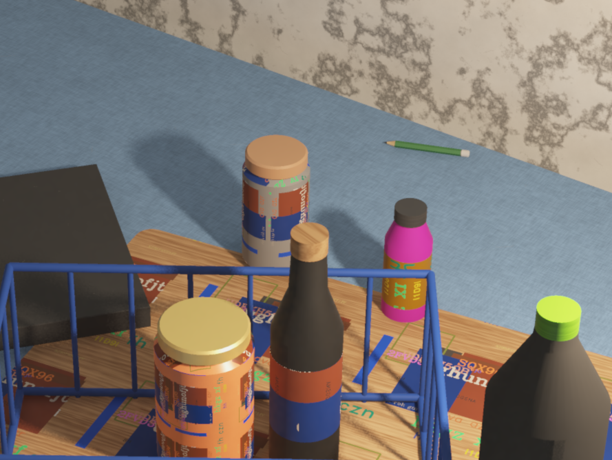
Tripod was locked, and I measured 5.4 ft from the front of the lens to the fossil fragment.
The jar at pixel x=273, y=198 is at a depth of 5.8 ft.
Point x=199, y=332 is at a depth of 5 ft.
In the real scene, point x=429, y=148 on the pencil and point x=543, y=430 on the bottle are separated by 2.5 ft, point to point.
